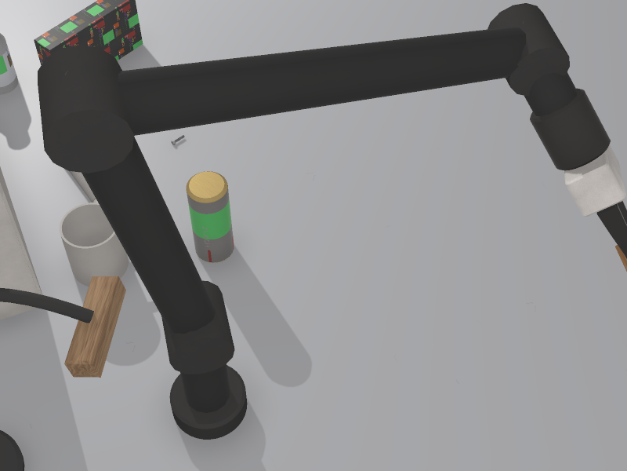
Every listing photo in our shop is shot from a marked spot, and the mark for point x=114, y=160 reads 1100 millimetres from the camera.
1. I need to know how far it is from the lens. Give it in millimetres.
The camera is 1100 millimetres from point x=114, y=160.
